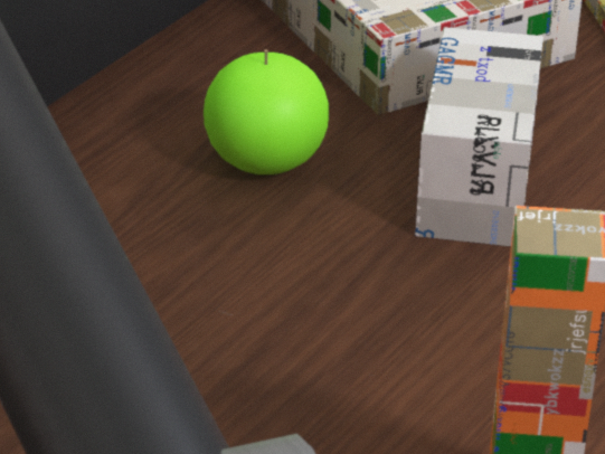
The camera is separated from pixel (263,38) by 138 cm.
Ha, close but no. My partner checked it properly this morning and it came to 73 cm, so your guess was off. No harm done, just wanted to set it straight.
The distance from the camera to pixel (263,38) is 73 cm.
